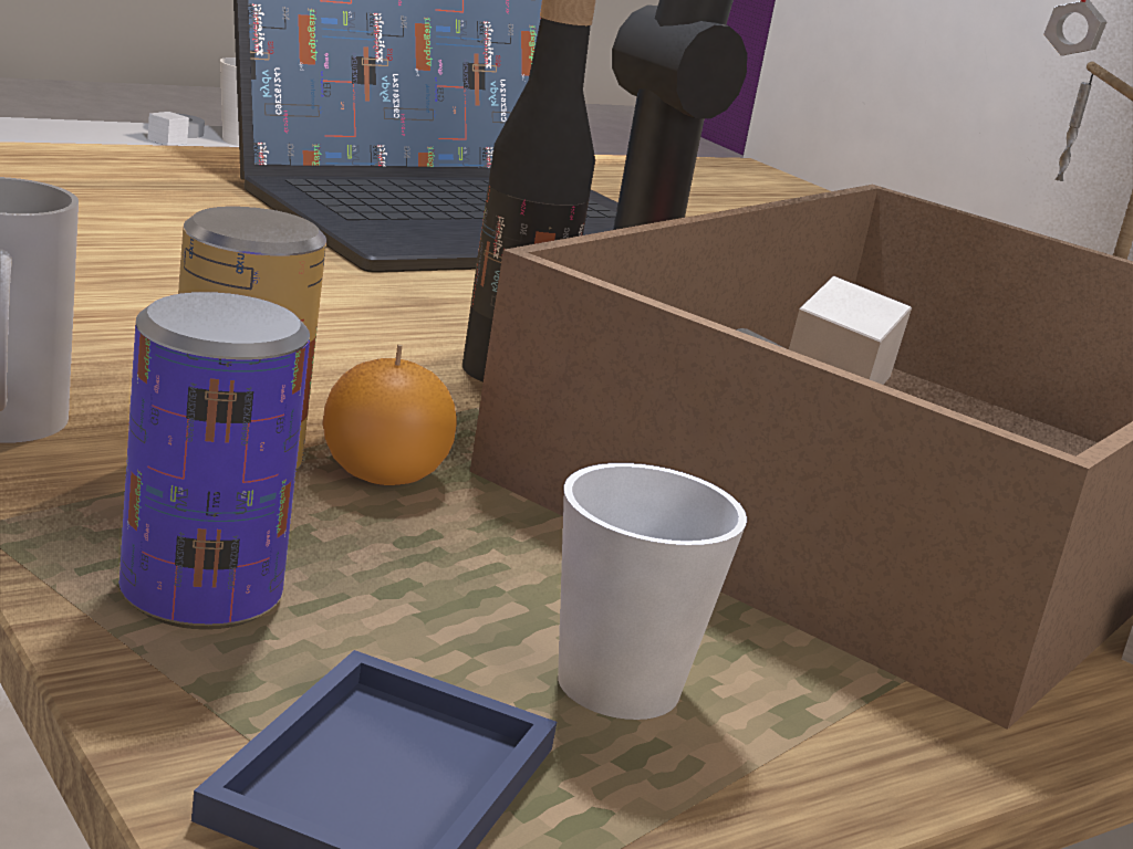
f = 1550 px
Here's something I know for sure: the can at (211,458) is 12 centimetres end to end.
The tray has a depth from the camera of 49.5 centimetres.
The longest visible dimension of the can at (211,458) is 12 centimetres.
